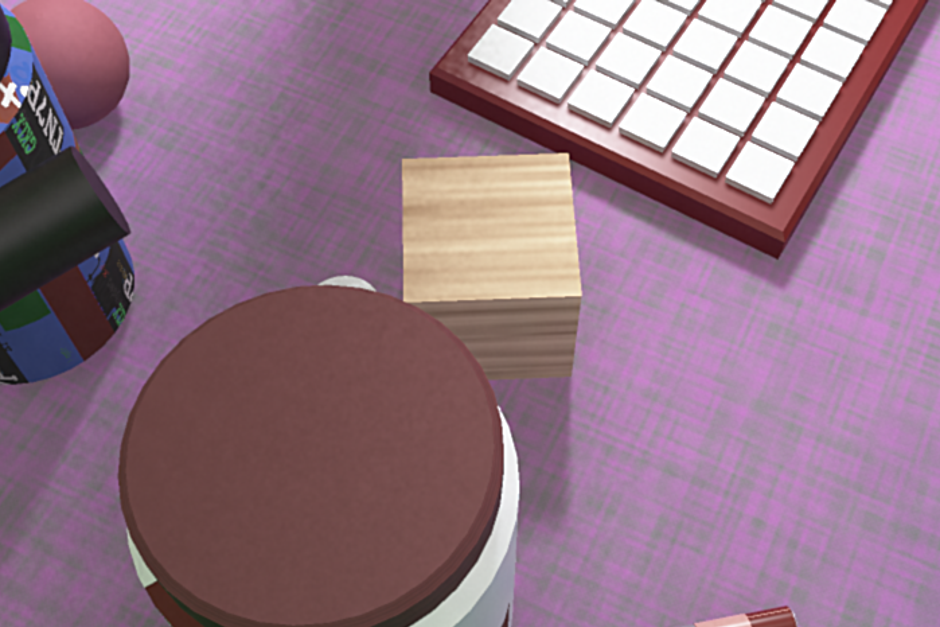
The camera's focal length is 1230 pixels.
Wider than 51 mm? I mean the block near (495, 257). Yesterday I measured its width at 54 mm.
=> Yes
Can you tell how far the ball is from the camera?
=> 435 mm
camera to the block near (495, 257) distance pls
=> 380 mm
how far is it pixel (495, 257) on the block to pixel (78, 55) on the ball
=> 175 mm
